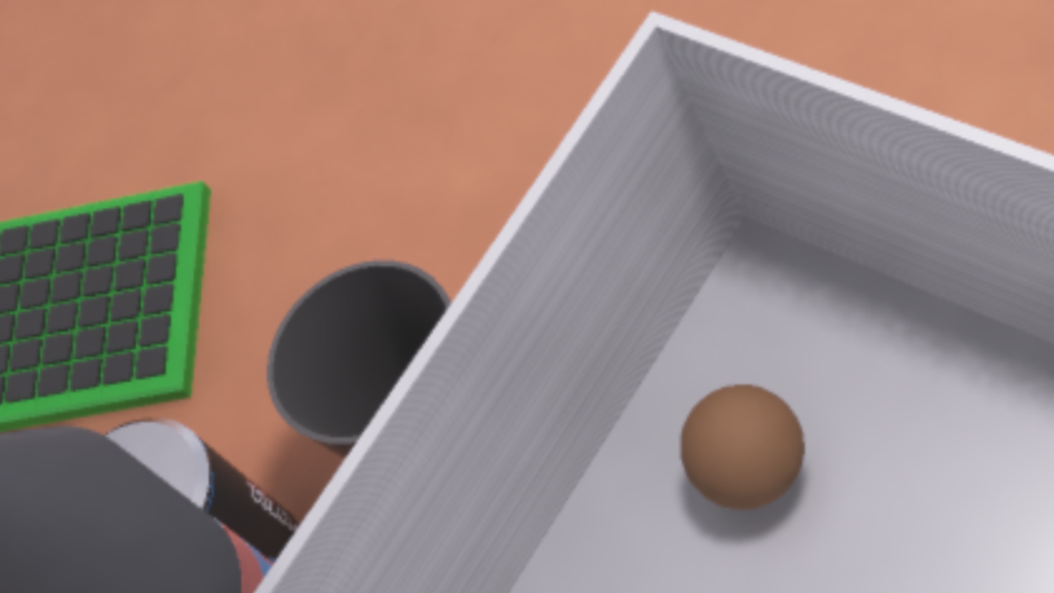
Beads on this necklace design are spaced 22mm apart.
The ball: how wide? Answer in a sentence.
The span of the ball from edge to edge is 55mm.

